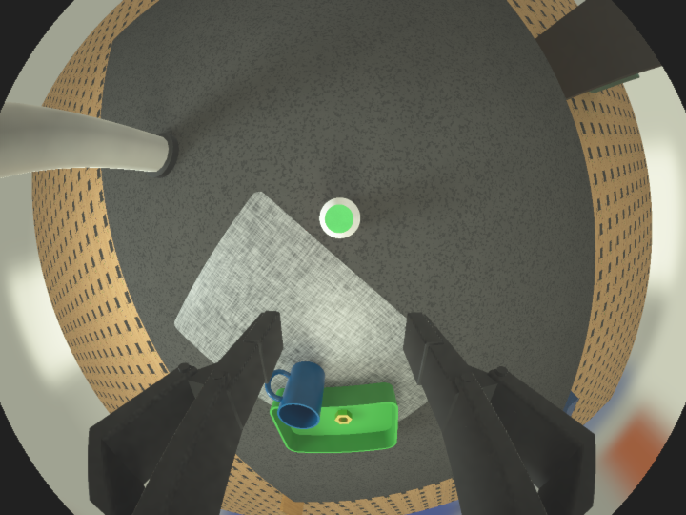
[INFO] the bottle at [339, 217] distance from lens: 23.7 cm
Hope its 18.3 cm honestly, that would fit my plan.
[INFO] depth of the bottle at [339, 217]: 23.7 cm
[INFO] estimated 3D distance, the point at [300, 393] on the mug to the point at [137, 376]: 254.2 cm
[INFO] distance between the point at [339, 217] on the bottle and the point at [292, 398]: 27.3 cm
